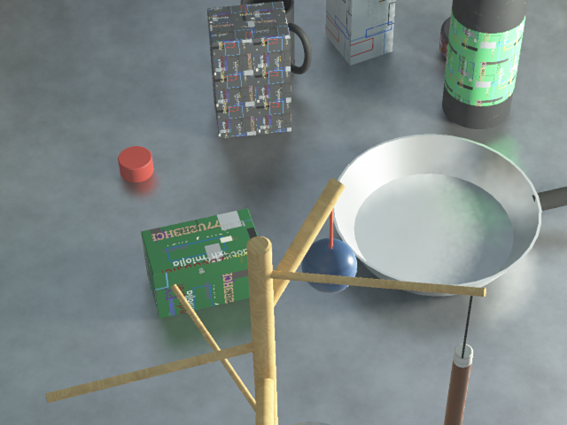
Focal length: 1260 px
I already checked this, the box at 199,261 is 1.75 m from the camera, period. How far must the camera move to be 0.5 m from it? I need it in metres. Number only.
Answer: 1.25
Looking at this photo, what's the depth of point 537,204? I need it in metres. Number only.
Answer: 1.87
